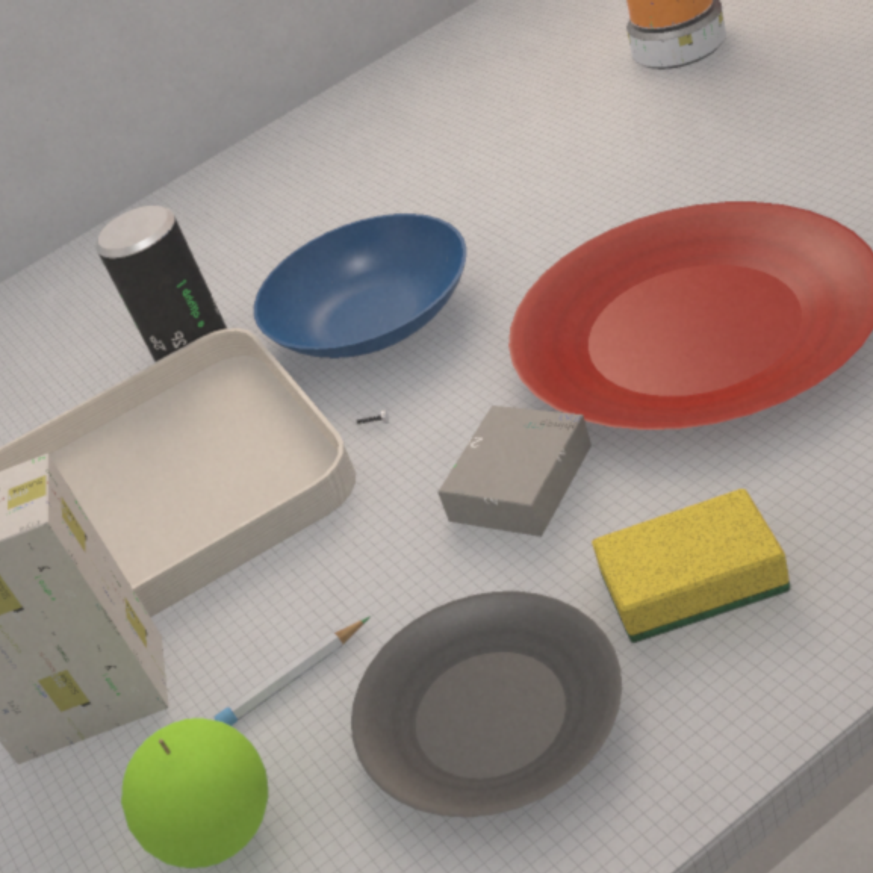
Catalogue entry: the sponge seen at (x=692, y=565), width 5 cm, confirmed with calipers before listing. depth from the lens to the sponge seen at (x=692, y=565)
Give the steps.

True span ≈ 5.0 cm (given)
Edge pixels: (675, 512), (710, 616)
Span in pixels = √((710 − 675)² + (616 − 512)²) = 110 px
Focal length ≈ 1320 px
Distance from the camera = focal length × true span ÷ span in pixels = 1320 × 5.0 ÷ 110 = 60.0 cm
